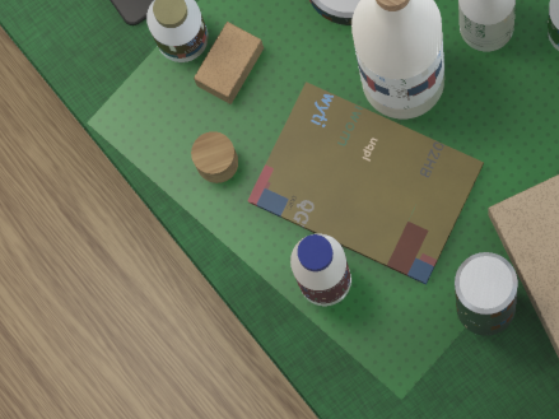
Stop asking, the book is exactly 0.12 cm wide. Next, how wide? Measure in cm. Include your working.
0.12 cm can't be right, so I'll go by the picture.
Distance from the camera: about 232.8 cm
Opposite edges: (338, 241), (393, 122)
Size in the image = sqrt((393 - 338)^2 + (241 - 122)^2) = 131 px
Focal length: about 2580 px
Real size = distance from the camera * size in the image / focal length = 232.8 * 131 / 2580 = 11.8 cm
